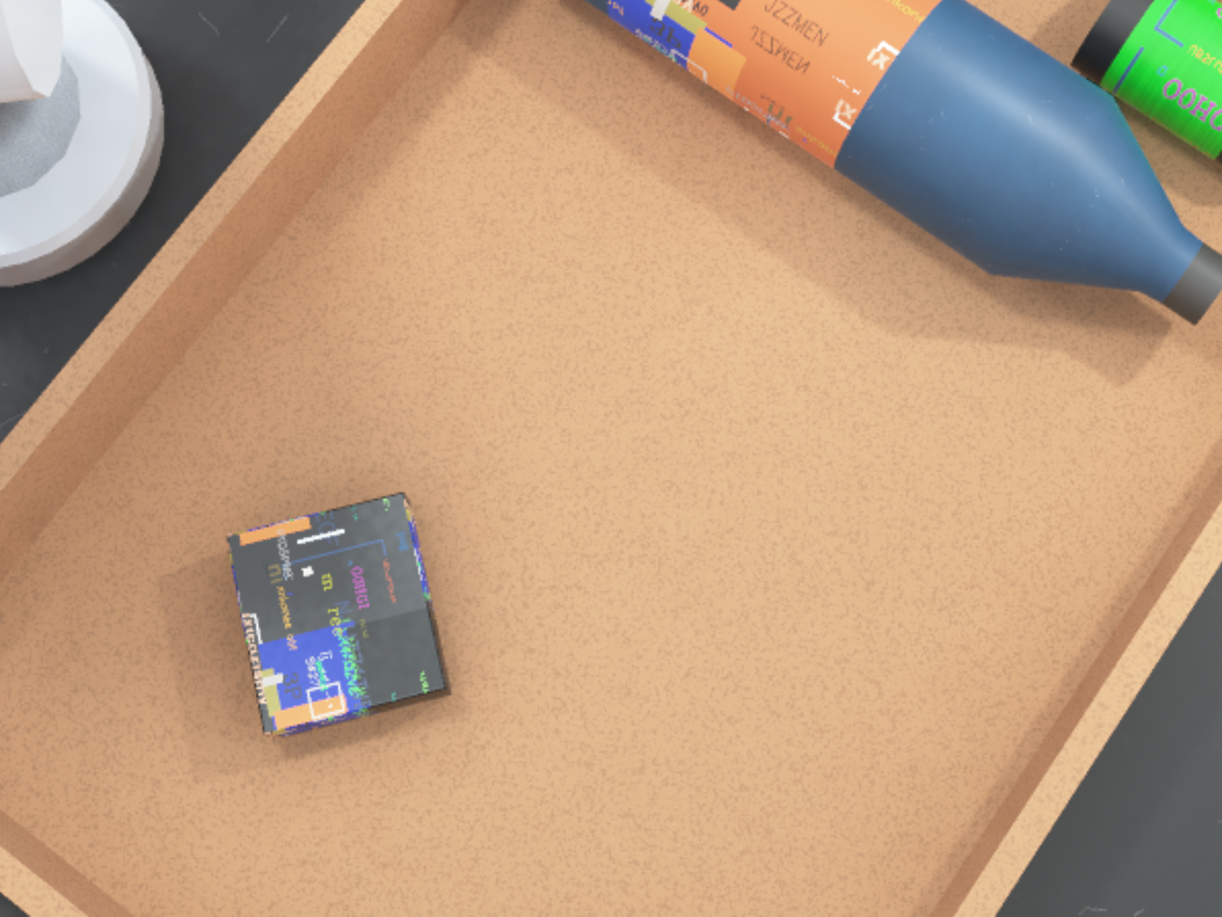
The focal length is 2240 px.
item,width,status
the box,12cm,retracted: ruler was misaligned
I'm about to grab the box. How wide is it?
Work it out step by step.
Depth ≈ 87.5 cm
Edges: (246, 636), (429, 596)
Span in pixels = √((429 − 246)² + (636 − 596)²) = 187 px
Real span = depth × span in pixels ÷ focal length = 87.5 × 187 ÷ 2240 = 7.3 cm
